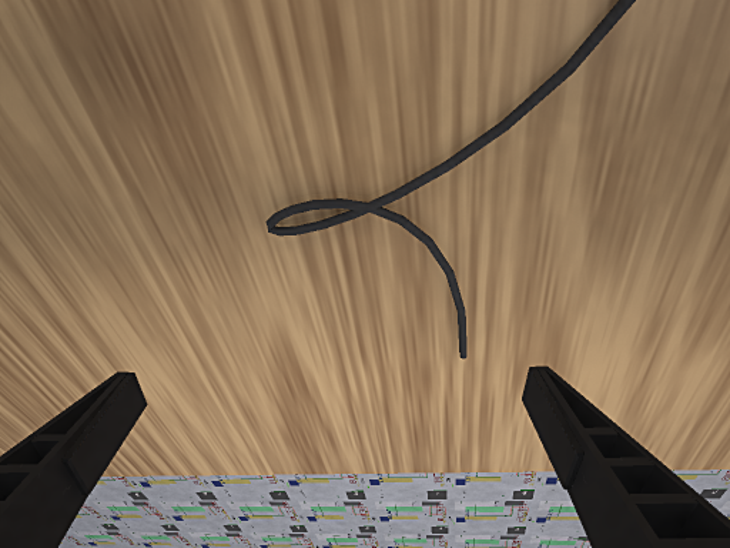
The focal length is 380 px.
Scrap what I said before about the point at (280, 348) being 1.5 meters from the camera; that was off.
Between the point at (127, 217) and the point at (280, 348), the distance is 0.102 meters.
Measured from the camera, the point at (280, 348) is 0.222 meters away.
